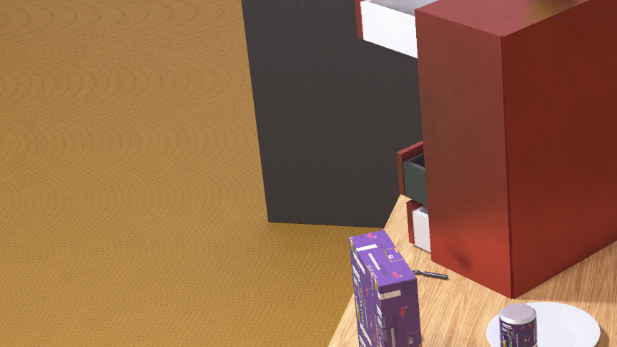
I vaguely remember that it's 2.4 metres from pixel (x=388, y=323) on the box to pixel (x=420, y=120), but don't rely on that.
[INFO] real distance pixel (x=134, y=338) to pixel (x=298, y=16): 0.9 metres
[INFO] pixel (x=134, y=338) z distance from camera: 3.8 metres
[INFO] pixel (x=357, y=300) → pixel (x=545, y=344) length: 0.3 metres
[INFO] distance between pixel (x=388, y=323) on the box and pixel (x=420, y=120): 2 metres
